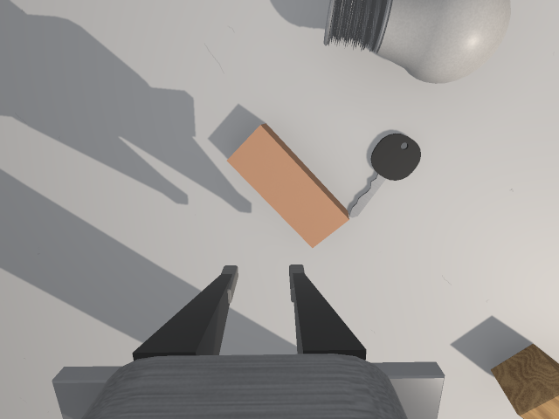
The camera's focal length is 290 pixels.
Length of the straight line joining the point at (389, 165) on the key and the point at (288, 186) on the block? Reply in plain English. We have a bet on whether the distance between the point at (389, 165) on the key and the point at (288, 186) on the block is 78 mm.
62 mm
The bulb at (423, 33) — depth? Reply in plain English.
120 mm or so.
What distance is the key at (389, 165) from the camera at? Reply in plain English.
The camera is 174 mm from the key at (389, 165).
